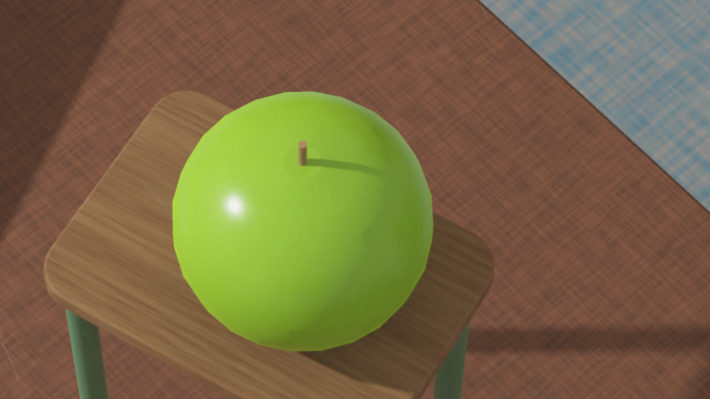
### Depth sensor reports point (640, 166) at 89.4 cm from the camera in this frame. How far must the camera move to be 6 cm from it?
83.4 cm

